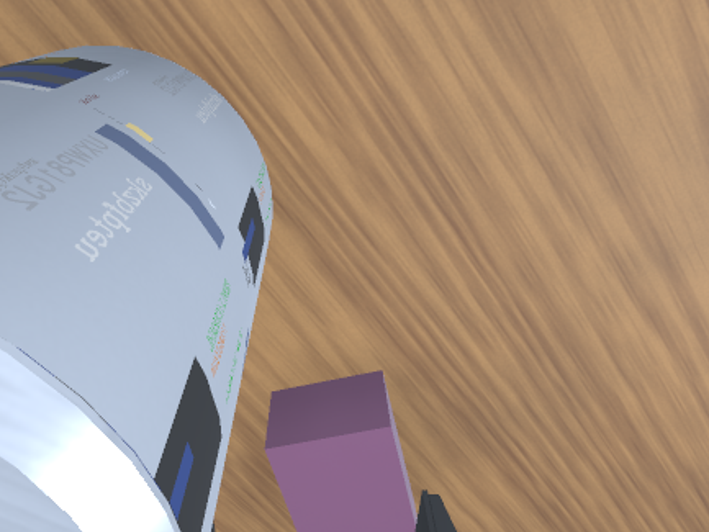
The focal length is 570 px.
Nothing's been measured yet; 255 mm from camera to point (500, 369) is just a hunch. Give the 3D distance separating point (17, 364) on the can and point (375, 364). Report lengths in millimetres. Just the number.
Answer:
138
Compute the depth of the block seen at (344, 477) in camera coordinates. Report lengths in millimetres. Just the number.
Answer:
159
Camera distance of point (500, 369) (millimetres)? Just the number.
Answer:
175
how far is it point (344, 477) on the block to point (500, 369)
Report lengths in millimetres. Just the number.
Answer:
57
